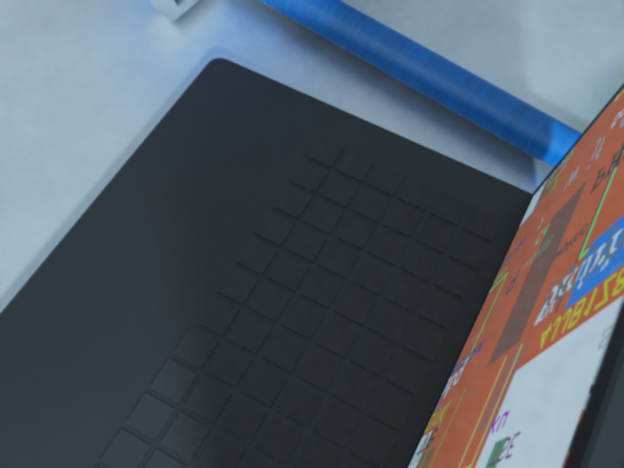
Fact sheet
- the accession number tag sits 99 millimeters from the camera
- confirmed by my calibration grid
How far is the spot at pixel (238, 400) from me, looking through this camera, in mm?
approx. 334 millimeters

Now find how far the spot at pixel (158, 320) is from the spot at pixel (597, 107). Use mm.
approx. 293 millimeters

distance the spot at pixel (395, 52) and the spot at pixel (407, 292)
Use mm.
approx. 153 millimeters

